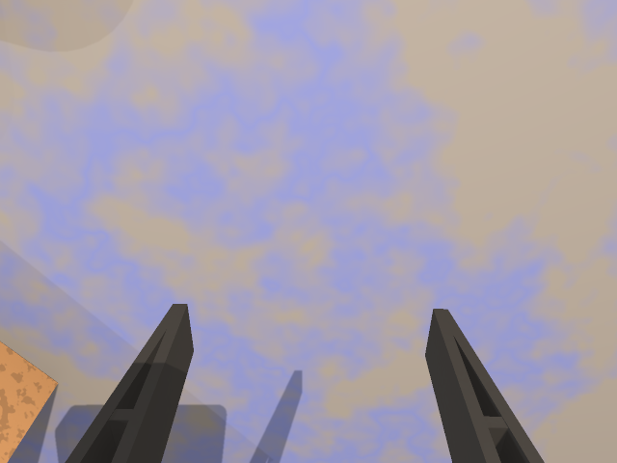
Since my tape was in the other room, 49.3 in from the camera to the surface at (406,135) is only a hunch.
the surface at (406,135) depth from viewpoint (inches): 6.5
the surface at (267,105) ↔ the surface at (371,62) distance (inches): 1.4
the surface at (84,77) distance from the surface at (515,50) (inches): 5.4
